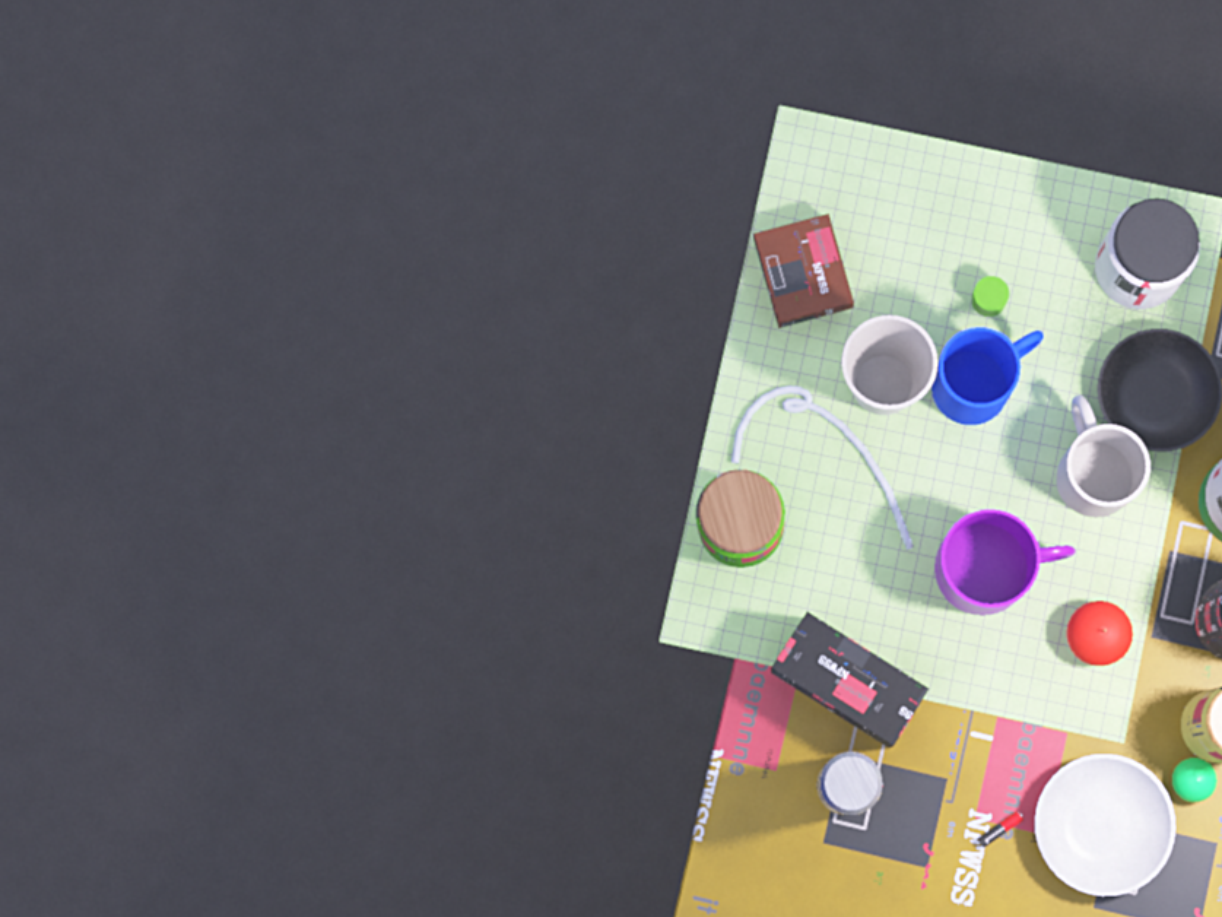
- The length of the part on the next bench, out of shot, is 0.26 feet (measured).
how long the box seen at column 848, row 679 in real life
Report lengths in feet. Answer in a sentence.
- It comes to about 0.4 feet.
